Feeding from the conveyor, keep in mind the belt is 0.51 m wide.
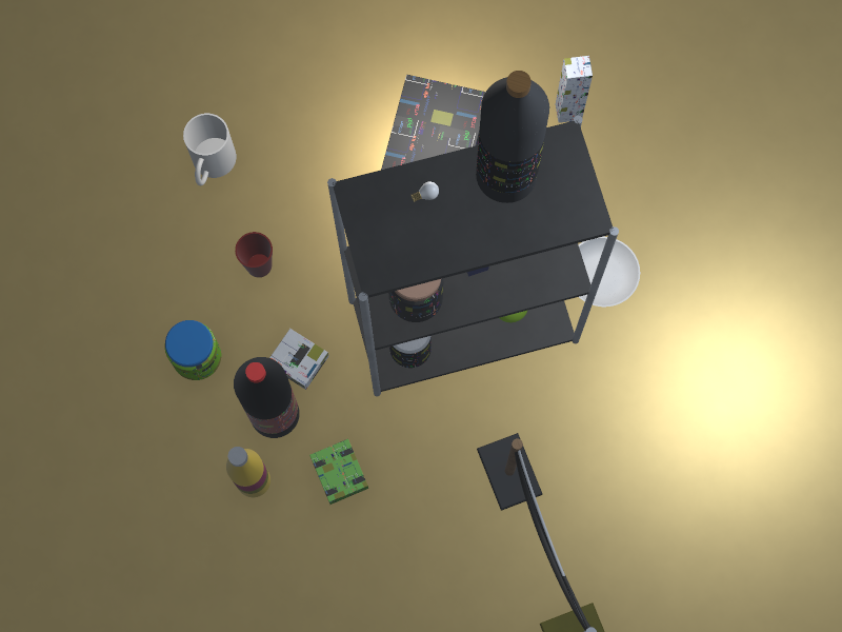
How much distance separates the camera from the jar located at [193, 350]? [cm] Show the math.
True size ≈ 8.6 cm
Opposite edges: (171, 364), (213, 336)
Apparent size = √((213 − 171)² + (364 − 336)²) = 50 px
Focal length ≈ 1500 px
Depth = focal length × true size ÷ apparent size = 1500 × 8.6 ÷ 50 = 258.0 cm
